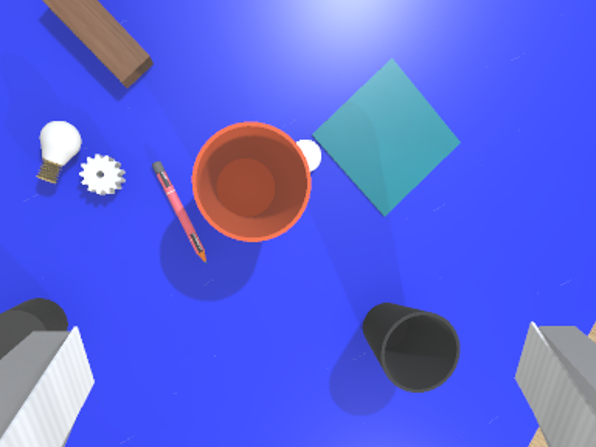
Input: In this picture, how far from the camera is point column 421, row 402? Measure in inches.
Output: 19.4
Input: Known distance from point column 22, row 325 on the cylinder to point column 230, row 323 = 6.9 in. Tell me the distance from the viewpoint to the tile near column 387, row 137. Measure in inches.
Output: 18.8
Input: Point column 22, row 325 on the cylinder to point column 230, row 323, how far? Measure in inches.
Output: 6.9
